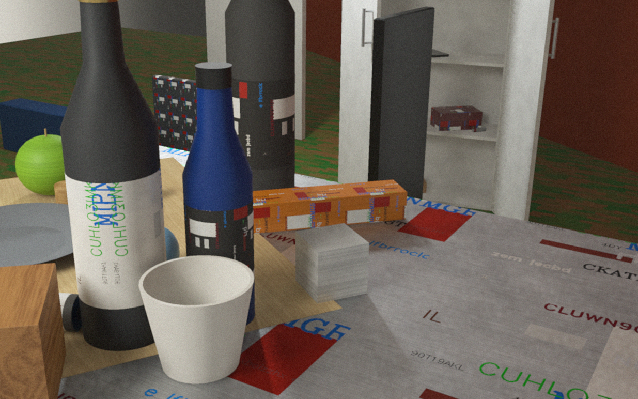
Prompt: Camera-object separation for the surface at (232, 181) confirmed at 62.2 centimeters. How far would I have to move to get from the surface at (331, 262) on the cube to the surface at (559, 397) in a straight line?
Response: approx. 23.4 centimeters

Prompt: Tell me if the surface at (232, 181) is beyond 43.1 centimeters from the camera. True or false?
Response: true

